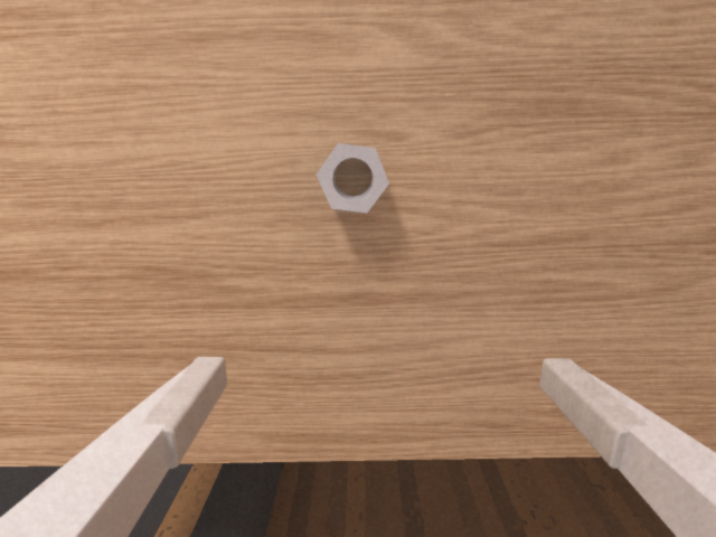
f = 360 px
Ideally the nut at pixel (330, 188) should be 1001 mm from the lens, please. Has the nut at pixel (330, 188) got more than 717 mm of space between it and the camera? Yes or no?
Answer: no
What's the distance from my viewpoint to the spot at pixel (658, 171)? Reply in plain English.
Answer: Along the camera's viewing axis, the spot at pixel (658, 171) is 194 mm out.
